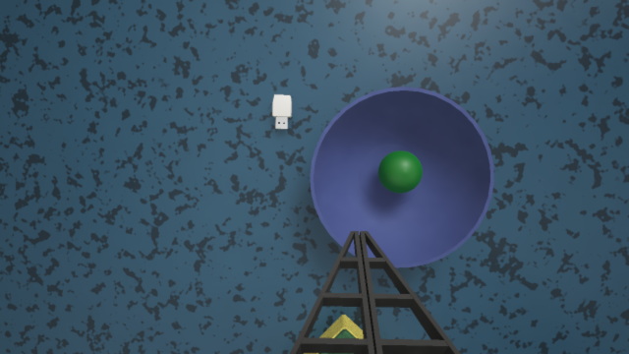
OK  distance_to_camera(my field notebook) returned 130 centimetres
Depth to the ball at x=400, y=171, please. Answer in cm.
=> 26.1 centimetres
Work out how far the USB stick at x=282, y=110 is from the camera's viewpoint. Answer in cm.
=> 29.6 centimetres
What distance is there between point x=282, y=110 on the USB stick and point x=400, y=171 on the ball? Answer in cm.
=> 12.8 centimetres
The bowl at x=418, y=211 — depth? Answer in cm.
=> 29.8 centimetres
